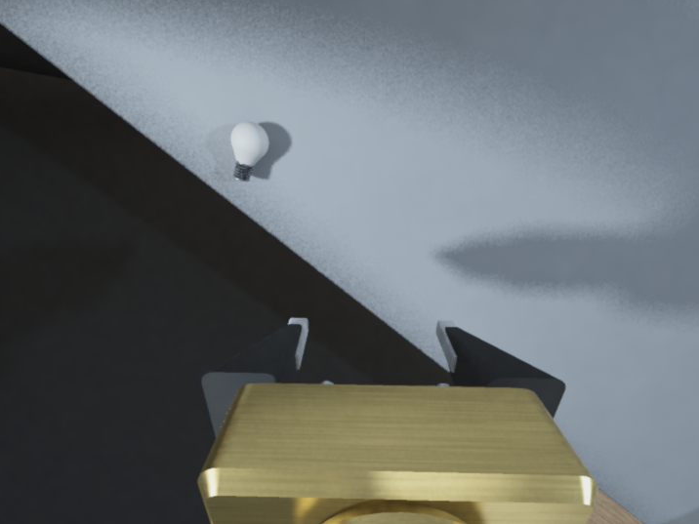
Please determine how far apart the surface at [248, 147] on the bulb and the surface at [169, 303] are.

10.4 inches.

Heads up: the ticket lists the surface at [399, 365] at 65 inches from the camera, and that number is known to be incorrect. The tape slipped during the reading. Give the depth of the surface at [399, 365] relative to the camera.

27.5 inches.

